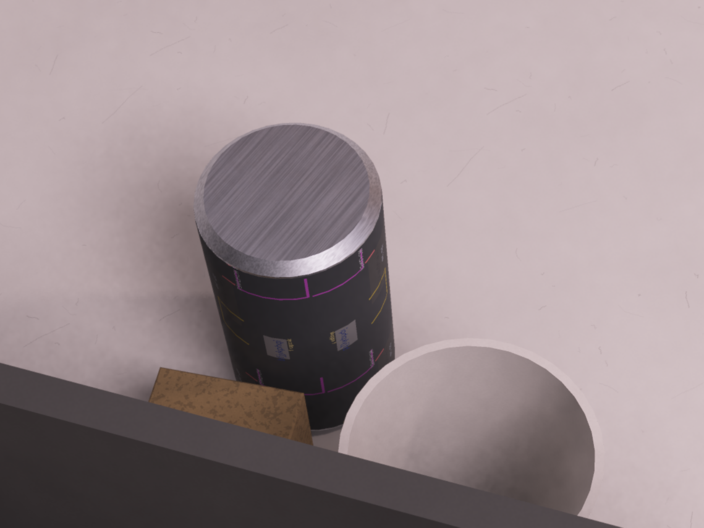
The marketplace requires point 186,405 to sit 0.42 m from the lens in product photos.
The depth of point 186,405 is 0.6 m.
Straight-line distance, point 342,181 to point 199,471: 0.18 m.
